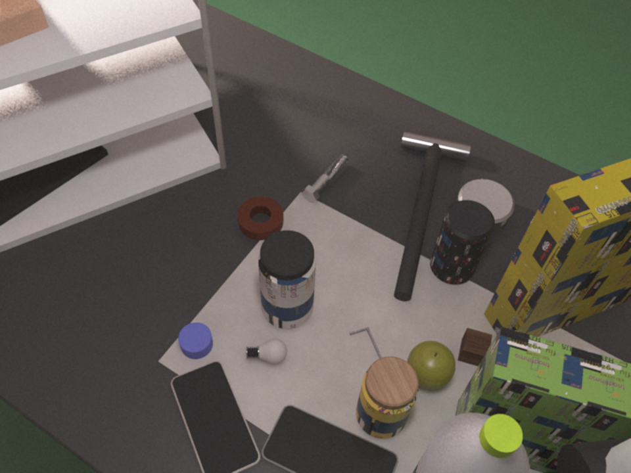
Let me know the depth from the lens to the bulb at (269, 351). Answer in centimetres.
84.9
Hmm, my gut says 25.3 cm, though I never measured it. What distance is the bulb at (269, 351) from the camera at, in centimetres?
84.9
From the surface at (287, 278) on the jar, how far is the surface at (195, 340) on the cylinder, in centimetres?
16.6
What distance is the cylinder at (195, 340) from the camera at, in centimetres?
86.2
